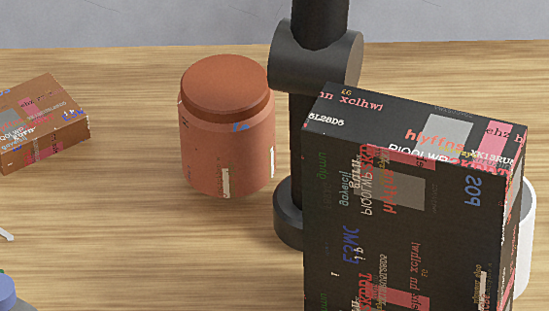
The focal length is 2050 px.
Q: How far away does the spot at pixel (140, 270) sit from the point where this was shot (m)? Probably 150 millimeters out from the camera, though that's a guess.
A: 1.72 m.
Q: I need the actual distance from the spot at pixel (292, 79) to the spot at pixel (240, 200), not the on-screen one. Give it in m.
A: 0.2 m.
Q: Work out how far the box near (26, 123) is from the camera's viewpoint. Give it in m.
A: 1.82 m.
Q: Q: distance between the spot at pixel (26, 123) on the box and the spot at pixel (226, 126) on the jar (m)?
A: 0.2 m.
